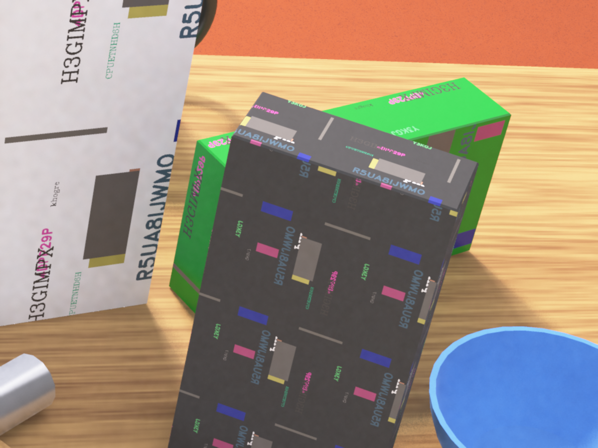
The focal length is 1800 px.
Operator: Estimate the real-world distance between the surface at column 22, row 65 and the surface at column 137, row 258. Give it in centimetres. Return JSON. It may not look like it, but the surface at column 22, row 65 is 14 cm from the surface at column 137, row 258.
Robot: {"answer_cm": 14}
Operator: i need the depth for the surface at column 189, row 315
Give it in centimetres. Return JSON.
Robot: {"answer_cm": 91.1}
